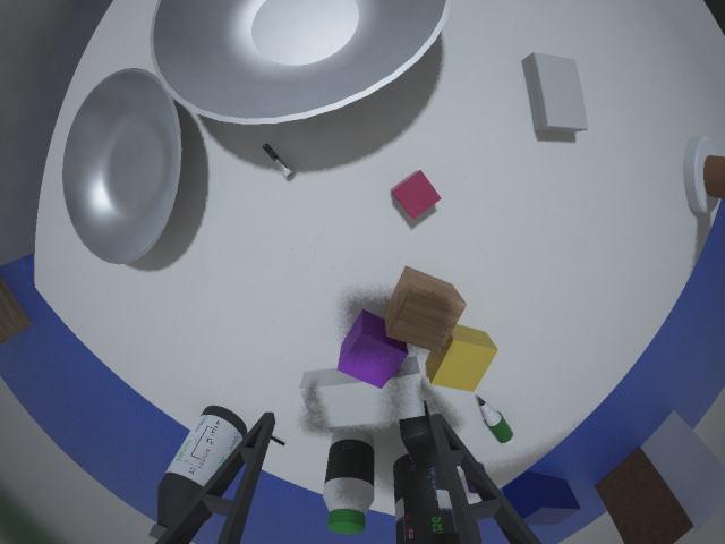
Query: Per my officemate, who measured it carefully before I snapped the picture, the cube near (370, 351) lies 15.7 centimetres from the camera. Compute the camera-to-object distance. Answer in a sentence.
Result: That's given as 15.7 centimetres.
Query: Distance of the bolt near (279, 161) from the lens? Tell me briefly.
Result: 15 centimetres.
